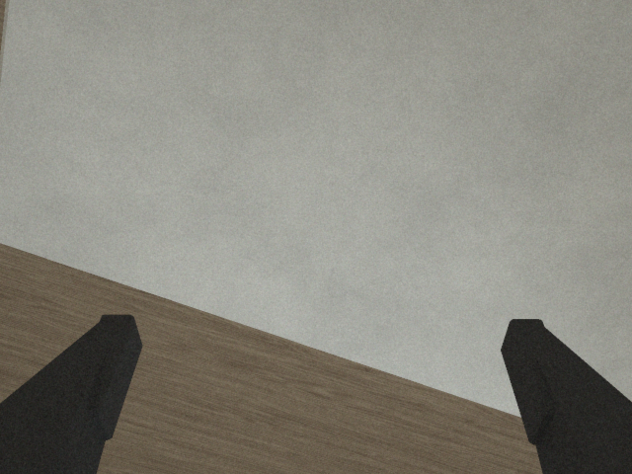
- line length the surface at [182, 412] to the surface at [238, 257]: 146.6 cm.
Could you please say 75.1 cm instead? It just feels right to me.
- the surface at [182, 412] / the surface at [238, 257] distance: 146.6 cm.
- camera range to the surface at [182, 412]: 159.1 cm.
